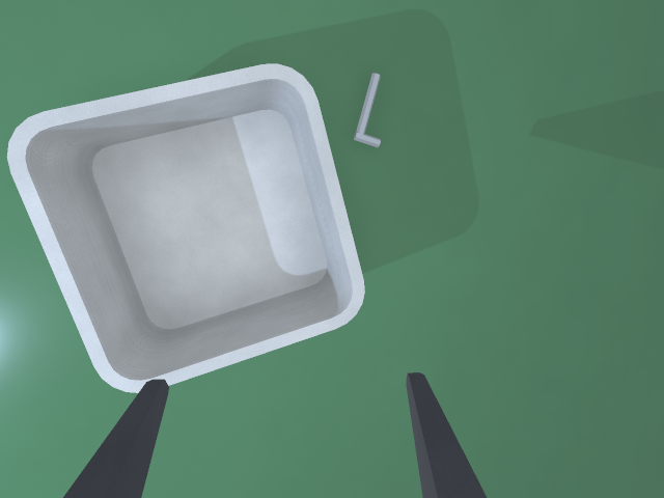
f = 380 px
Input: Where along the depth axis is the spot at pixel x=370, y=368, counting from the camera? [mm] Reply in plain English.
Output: 308 millimetres.
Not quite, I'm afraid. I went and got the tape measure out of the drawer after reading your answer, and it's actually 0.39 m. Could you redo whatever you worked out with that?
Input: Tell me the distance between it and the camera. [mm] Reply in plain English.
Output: From what you told me, 390 millimetres.
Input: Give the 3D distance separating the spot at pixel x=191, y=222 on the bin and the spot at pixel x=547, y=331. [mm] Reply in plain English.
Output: 396 millimetres
